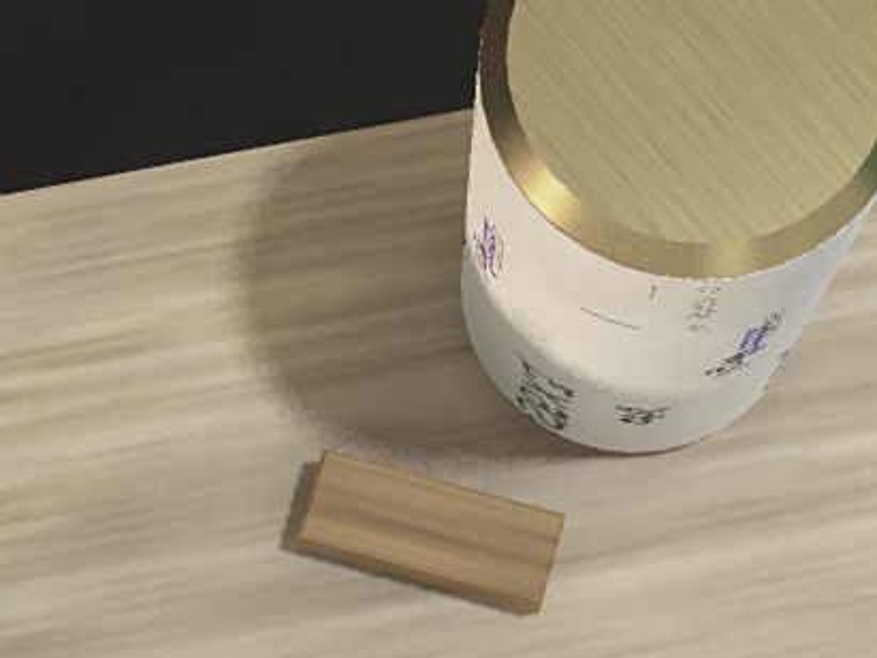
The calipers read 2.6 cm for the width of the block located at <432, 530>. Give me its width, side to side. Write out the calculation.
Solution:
Physical size = 2.6 cm, as given
Answer: 2.6 cm
